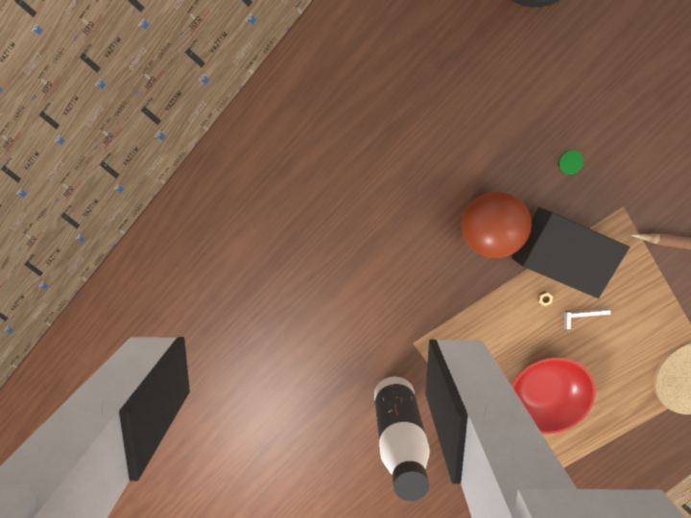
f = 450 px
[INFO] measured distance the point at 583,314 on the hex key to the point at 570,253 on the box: 86 mm
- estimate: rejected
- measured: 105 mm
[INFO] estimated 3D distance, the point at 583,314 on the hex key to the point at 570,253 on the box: 105 mm
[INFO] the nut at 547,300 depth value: 585 mm
